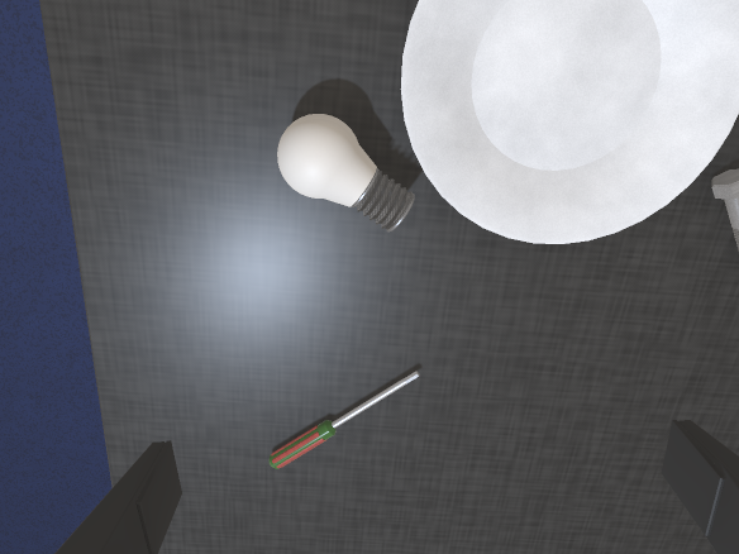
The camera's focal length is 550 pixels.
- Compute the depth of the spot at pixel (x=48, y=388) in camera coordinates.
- approx. 58.7 in
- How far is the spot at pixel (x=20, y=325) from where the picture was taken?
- approx. 55.6 in
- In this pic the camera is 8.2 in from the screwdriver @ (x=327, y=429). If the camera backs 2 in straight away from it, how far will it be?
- 10.2 in
